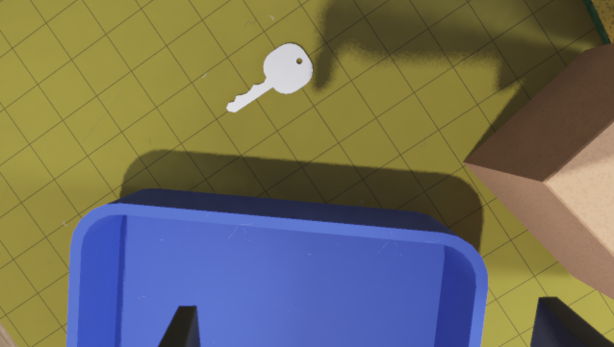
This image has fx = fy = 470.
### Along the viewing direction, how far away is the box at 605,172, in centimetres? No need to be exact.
20 cm.

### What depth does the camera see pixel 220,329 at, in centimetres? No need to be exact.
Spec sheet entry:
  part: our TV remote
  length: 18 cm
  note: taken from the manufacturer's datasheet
Looks like 30 cm.

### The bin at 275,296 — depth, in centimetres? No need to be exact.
Roughly 30 cm from the viewpoint.

